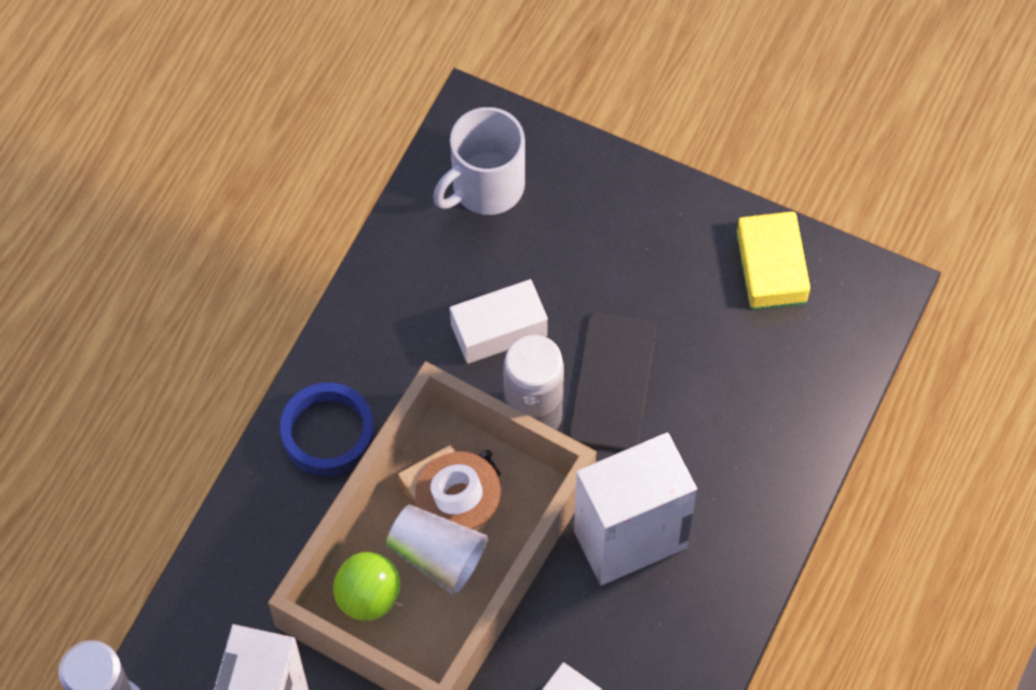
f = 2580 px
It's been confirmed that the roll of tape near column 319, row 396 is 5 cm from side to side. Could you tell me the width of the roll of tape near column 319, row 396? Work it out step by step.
Real span = 5.0 cm, as given
Answer: 5.0 cm
